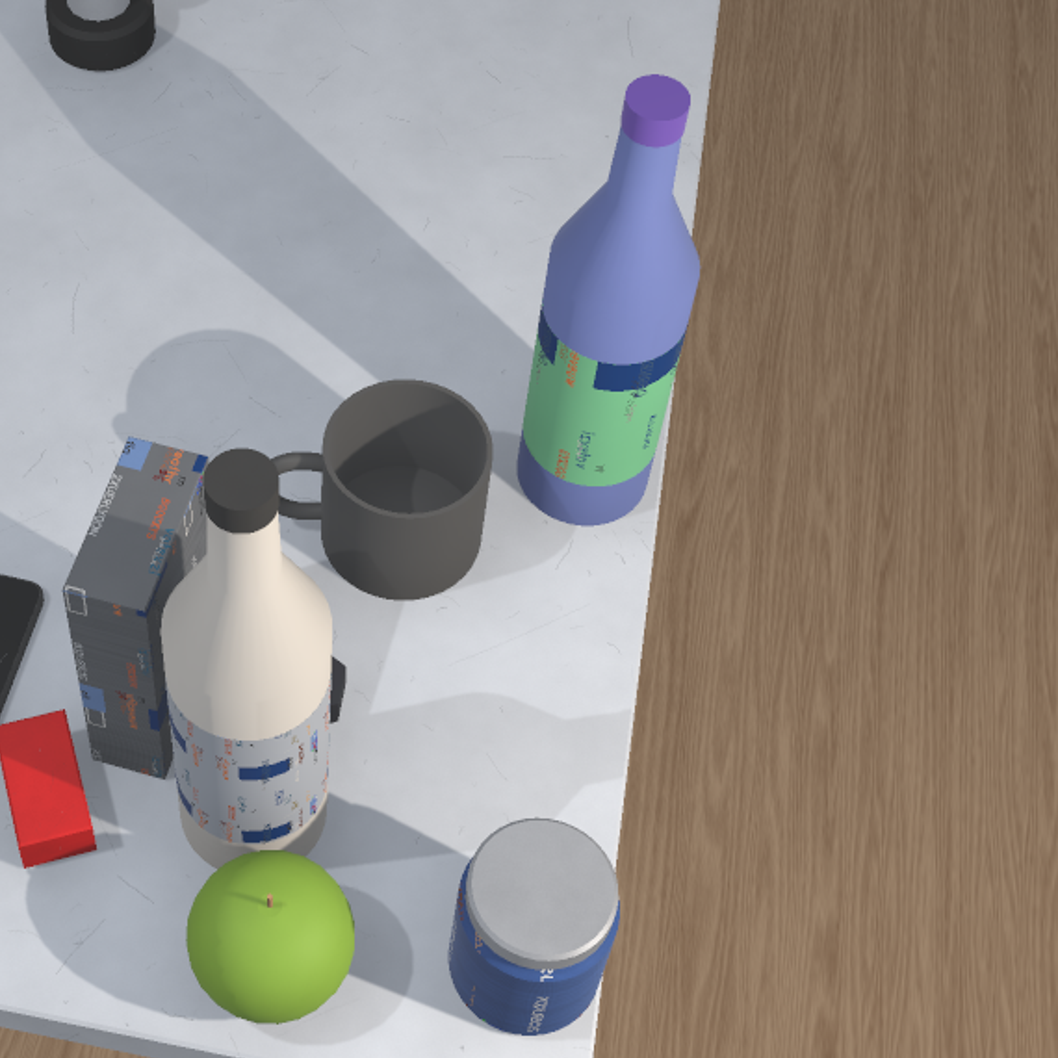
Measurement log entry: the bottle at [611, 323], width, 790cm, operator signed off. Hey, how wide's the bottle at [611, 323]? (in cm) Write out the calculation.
790cm can't be right, so I'll go by the picture.
Distance from the camera ≈ 101.2 cm
Edges: (546, 281), (688, 317)
Apparent size = √((688 − 546)² + (317 − 281)²) = 146 px
Focal length ≈ 2020 px
Real size = distance from the camera × apparent size / focal length = 101.2 × 146 / 2020 = 7.3 cm
